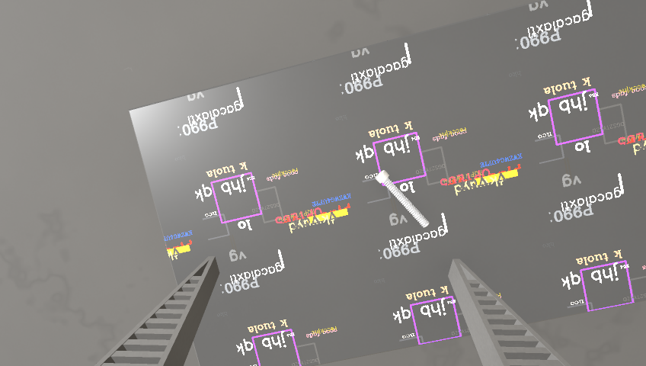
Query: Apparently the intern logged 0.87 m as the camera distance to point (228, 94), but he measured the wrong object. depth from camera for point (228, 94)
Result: Approx. 0.116 m.
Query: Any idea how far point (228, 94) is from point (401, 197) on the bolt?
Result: Approx. 0.076 m.
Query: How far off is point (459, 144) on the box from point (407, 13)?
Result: Approx. 0.067 m.
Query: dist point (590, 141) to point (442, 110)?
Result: Approx. 0.055 m.
